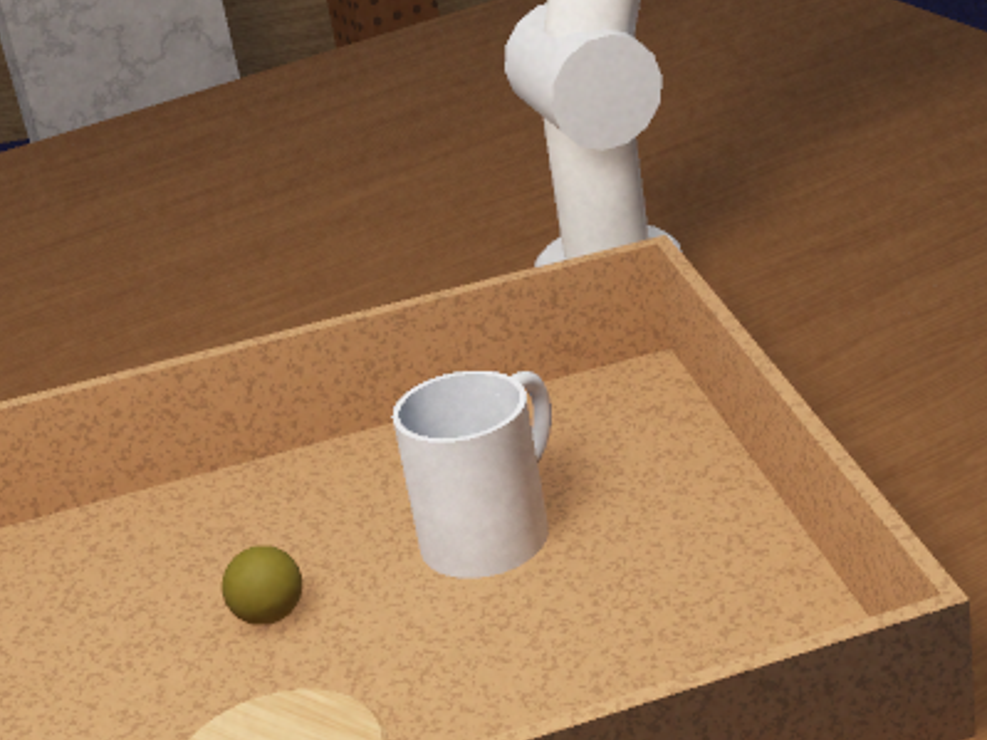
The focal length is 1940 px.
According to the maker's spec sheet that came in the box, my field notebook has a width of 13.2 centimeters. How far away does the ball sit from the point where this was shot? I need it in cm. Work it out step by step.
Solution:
Actual size ≈ 3.8 cm
Endpoints: (221, 585), (300, 585)
Size in the image = 300 - 221 = 79 px
Depth = focal length * actual size / size in the image = 1940 * 3.8 / 79 = 93.3 cm
